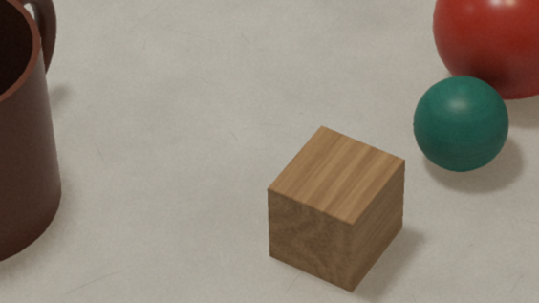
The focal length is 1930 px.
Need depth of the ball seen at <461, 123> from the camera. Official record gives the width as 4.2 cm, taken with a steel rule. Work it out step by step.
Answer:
True size = 4.2 cm (from the question)
Opposite edges: (427, 90), (494, 157)
Size in pixels = sqrt((494 - 427)^2 + (157 - 90)^2) = 95 px
Distance = focal length * true size / size in pixels = 1930 * 4.2 / 95 = 85.3 cm
